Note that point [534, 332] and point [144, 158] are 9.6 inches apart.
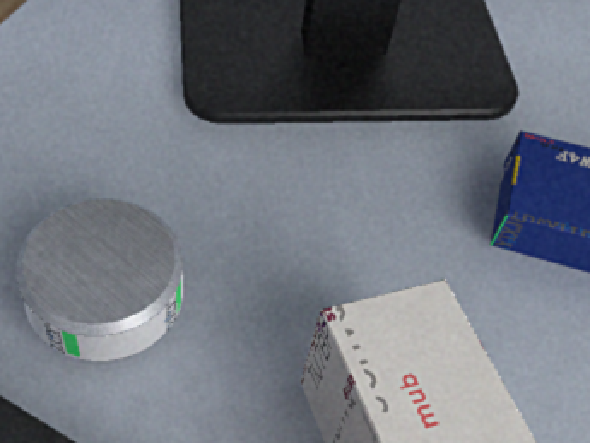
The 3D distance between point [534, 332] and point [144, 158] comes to 9.6 inches.
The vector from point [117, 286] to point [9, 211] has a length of 4.2 inches.
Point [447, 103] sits 20.6 inches from the camera.
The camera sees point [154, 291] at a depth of 15 inches.
